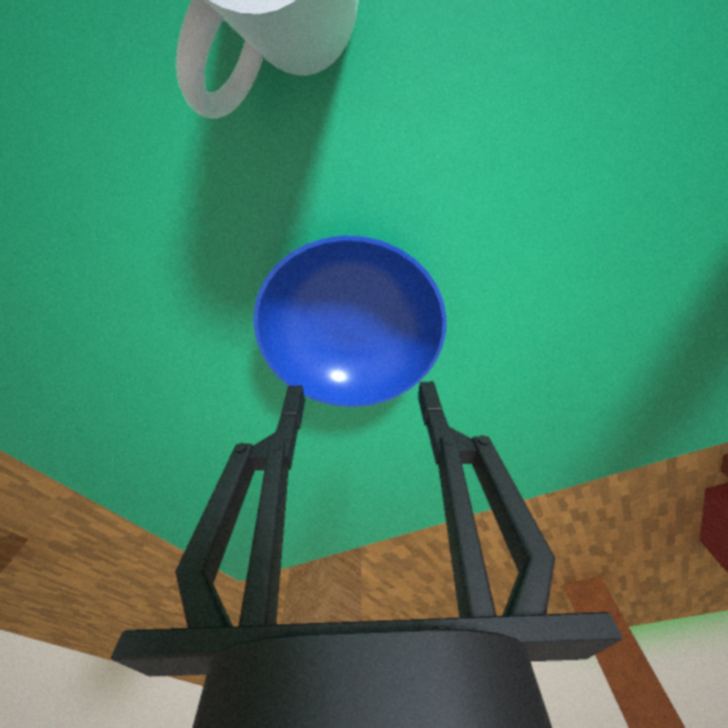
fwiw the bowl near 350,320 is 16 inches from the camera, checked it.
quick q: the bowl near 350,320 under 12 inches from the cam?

no

